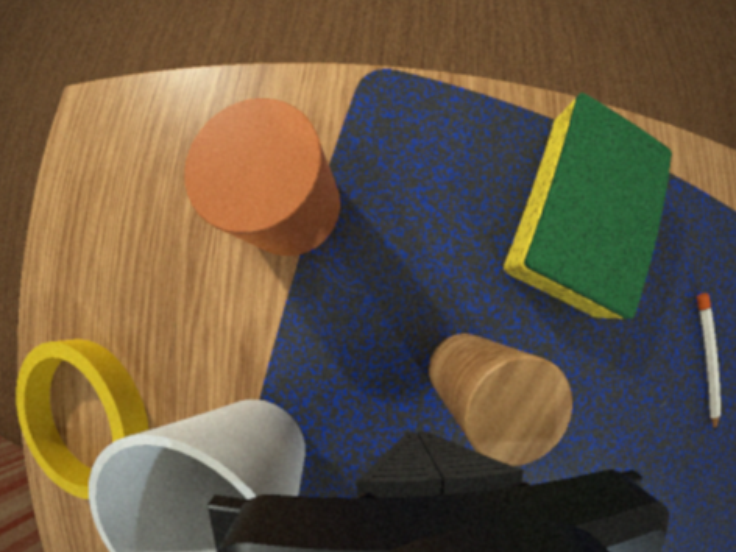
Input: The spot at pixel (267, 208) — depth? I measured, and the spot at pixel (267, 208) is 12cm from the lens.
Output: 12cm
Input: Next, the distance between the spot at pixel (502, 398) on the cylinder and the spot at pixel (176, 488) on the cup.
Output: Around 13.4cm
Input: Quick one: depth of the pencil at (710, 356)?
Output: Around 16.5cm
